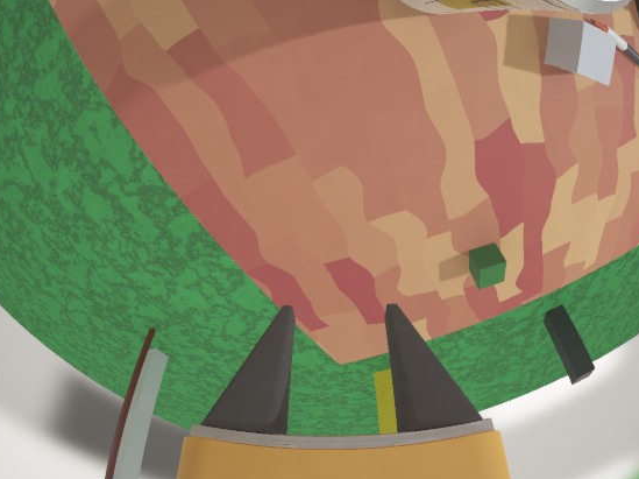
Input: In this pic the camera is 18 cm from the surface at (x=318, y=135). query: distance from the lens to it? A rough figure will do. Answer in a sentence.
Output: No need to estimate: it's 18 cm.
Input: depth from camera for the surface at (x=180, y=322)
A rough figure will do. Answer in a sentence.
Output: The camera is 171 cm from the surface at (x=180, y=322).
